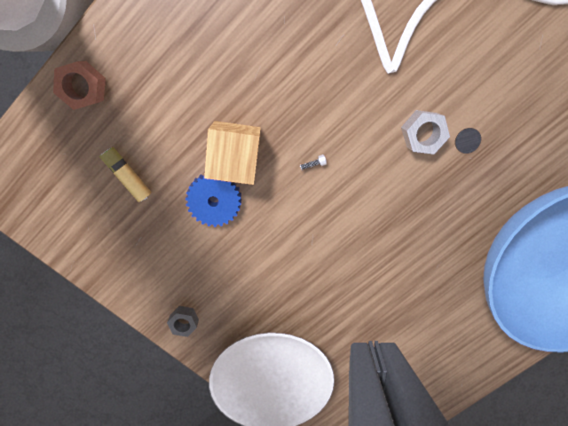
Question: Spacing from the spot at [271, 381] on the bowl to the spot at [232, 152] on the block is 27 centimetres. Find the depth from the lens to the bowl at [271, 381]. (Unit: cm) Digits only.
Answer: 45.4

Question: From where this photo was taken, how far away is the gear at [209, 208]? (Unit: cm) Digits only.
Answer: 36.8

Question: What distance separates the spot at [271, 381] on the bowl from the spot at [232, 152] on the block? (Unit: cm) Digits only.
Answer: 27

